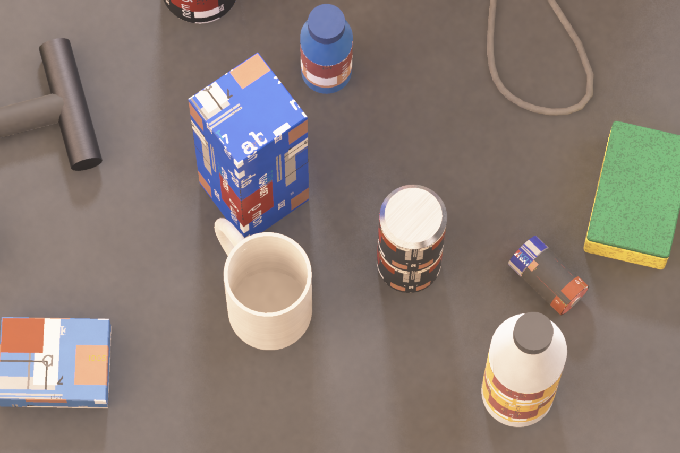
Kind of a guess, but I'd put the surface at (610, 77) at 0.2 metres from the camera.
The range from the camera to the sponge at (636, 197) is 2.4 metres.
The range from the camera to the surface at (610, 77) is 2.4 metres.
